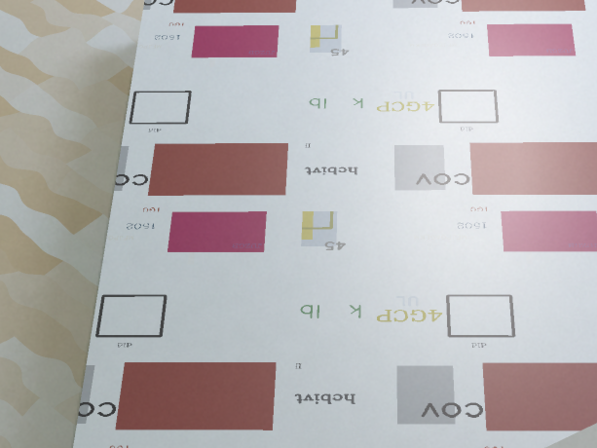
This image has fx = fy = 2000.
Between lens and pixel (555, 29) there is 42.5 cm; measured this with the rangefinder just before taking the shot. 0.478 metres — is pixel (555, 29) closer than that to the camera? yes
